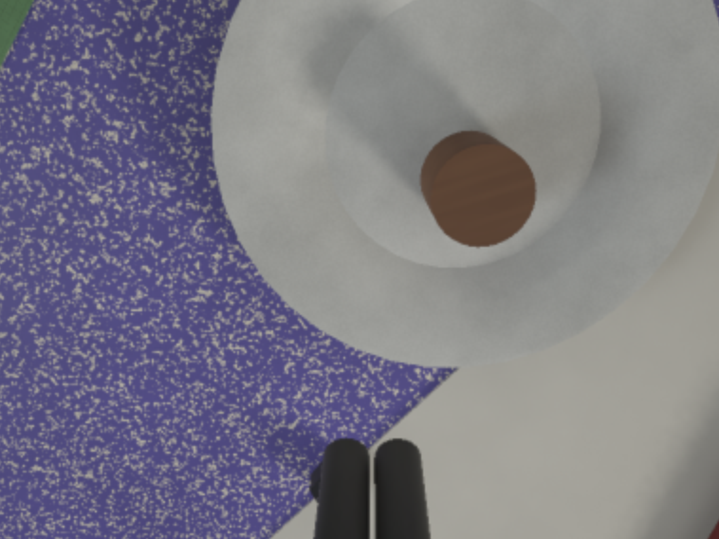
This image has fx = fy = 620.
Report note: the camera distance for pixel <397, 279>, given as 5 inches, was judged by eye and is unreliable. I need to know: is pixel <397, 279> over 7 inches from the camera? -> Yes
